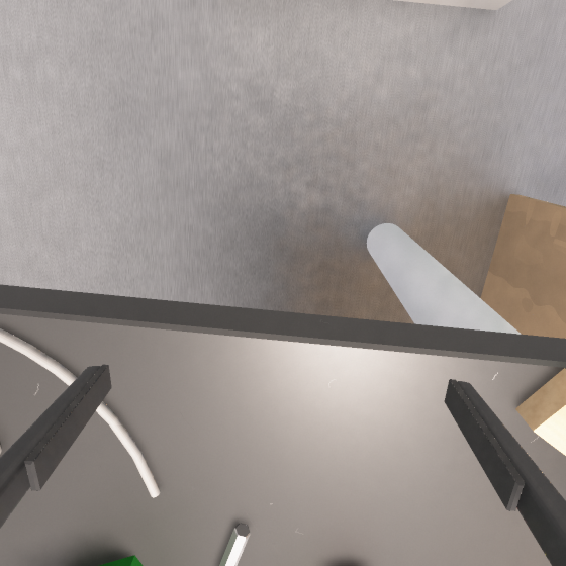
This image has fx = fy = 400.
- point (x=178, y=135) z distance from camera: 0.871 m
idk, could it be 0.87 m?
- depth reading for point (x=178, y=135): 0.871 m
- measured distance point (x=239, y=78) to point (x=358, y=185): 0.341 m
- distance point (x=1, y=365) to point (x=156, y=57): 0.818 m
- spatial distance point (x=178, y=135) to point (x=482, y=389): 0.844 m
